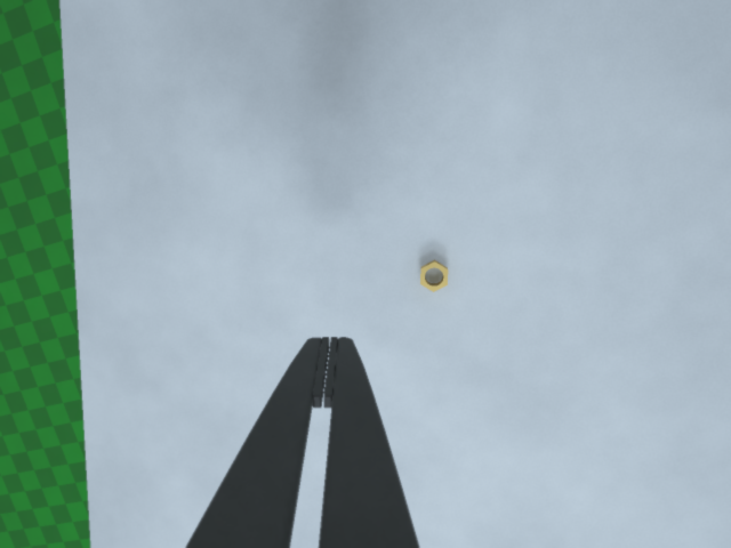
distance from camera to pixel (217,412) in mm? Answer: 236 millimetres
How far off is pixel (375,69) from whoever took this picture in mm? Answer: 191 millimetres
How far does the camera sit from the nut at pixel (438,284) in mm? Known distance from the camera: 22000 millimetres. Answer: Roughly 199 millimetres. The 22000 millimetres figure must have the wrong number or unit.
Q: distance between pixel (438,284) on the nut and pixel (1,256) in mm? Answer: 248 millimetres
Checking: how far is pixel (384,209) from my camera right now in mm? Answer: 202 millimetres
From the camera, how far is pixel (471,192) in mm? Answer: 195 millimetres
